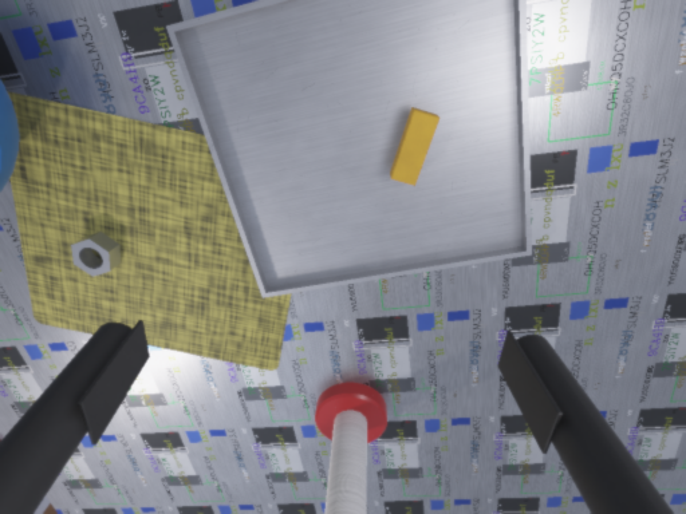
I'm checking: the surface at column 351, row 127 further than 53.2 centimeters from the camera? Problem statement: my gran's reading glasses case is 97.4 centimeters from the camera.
no

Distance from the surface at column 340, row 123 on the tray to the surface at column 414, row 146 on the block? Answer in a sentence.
They're about 6.9 centimeters apart.

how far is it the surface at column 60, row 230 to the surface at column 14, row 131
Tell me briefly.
~12.2 centimeters

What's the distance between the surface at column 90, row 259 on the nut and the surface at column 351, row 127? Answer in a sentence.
That's roughly 31 centimeters.

